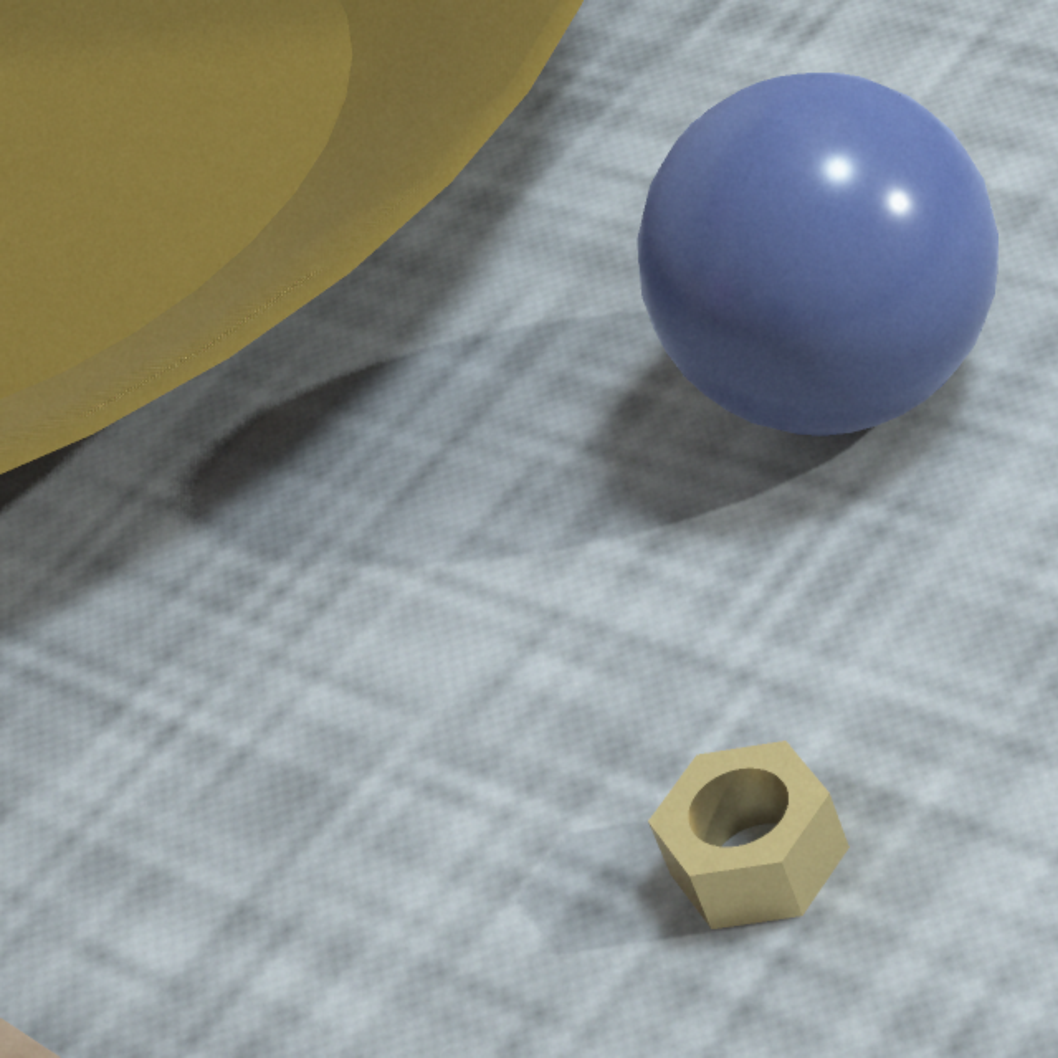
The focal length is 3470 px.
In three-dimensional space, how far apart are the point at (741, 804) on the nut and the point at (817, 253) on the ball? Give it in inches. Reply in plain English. Approximately 2.3 inches.
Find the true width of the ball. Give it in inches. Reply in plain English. I'd estimate 1.5 inches.
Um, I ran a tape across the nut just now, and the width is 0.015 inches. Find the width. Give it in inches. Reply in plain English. I think there's been a mix-up: it looks like 0.7 inches, not 0.015 inches.
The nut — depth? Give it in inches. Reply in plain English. Close to 13.7 inches.
